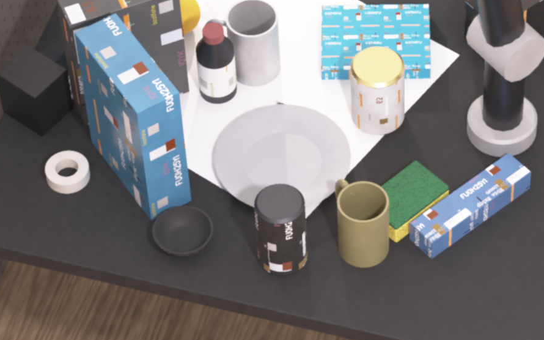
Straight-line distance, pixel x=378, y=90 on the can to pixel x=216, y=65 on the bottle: 0.23 m.
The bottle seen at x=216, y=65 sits 3.25 m from the camera.
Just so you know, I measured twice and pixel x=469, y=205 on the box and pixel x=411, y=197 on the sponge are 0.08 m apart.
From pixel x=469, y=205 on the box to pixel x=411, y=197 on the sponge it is 0.08 m.
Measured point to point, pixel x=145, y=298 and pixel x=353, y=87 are 0.85 m apart.
